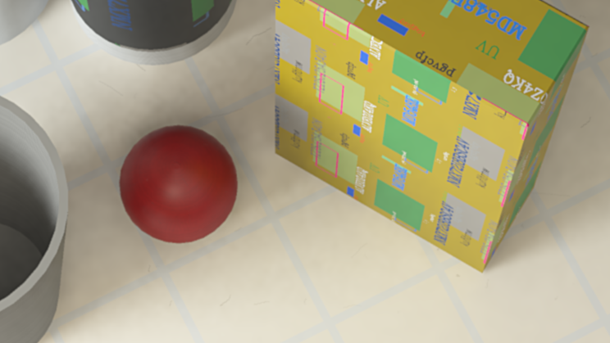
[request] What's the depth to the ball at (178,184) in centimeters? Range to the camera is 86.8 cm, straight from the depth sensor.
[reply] No need to estimate: it's 86.8 cm.
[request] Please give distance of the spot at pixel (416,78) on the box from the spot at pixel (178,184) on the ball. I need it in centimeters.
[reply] 14.2 cm
